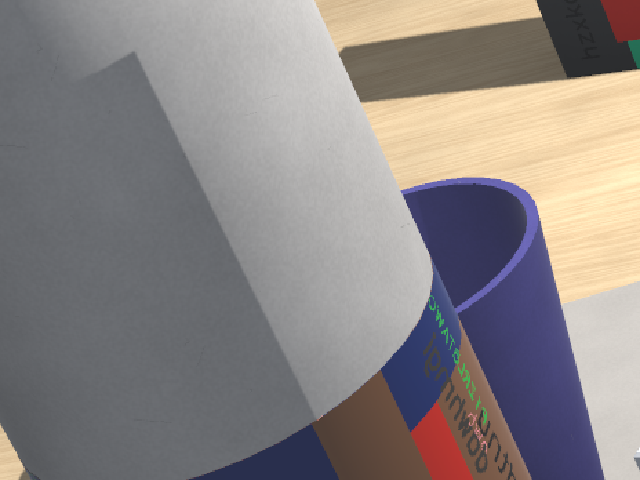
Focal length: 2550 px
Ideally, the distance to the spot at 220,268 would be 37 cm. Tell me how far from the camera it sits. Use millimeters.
436 mm
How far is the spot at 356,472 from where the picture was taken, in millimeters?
459 mm
